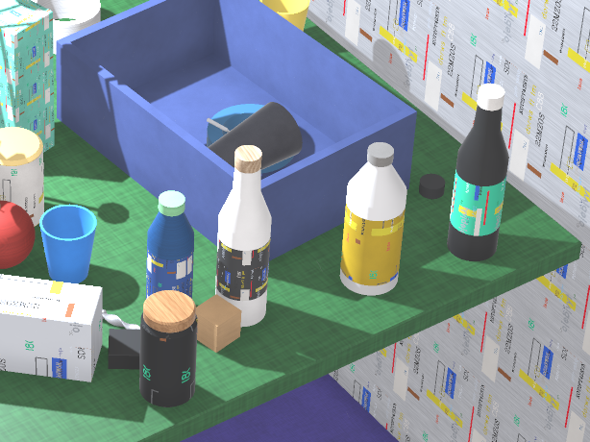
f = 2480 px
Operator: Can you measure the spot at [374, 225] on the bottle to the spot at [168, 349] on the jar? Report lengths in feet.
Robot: 1
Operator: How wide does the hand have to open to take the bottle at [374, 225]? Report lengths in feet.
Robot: 0.2
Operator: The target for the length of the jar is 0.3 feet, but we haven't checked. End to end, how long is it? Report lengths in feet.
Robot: 0.4
